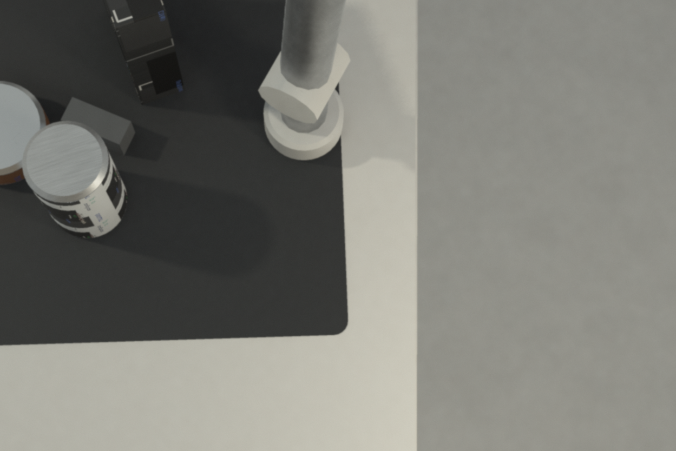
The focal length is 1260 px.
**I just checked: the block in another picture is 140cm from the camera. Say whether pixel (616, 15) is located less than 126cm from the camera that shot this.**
no

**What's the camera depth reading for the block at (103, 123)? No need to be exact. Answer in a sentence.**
Seen from the camera, the block at (103, 123) lies at a depth of 108cm.

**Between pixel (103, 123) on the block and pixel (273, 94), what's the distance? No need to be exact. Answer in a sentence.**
The direct distance between pixel (103, 123) on the block and pixel (273, 94) works out to 18cm.

